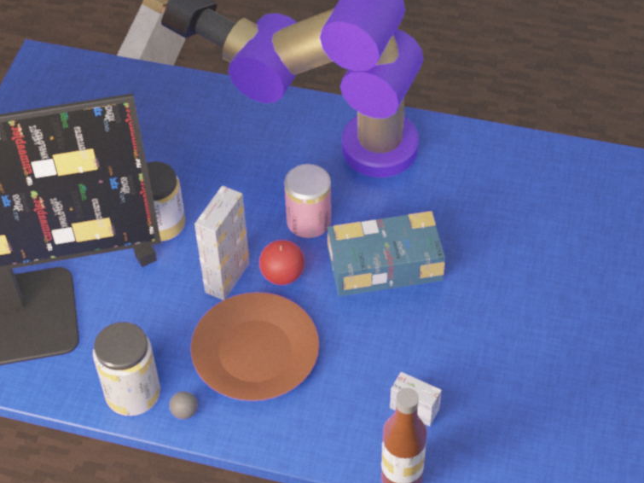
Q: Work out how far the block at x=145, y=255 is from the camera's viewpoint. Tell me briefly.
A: I'd estimate 214 cm.
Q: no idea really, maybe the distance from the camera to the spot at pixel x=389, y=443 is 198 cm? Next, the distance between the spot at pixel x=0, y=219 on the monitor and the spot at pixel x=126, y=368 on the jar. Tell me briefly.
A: ~28 cm
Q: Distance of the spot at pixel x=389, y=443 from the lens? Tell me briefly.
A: The spot at pixel x=389, y=443 sits about 180 cm away.
